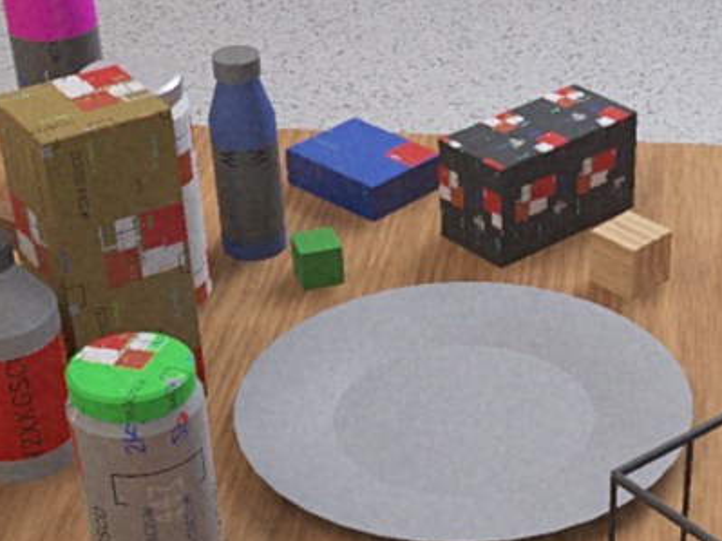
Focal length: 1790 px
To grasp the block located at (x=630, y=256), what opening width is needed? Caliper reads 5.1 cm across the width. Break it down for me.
Real span ≈ 5.1 cm (your figure)
There's nothing to calculate: the width is 5.1 cm.
